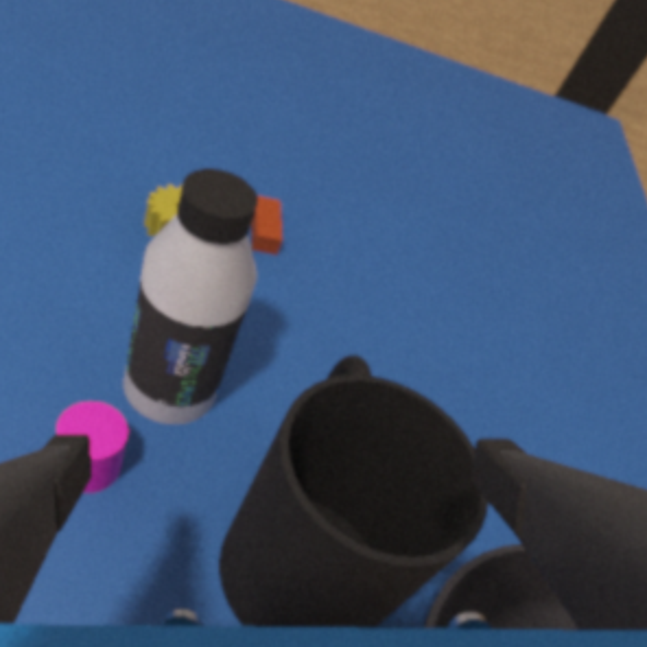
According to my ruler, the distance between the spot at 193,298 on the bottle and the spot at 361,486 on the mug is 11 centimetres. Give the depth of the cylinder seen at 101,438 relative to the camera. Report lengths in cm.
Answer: 26.9 centimetres
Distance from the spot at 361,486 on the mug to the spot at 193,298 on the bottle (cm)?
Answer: 11 centimetres
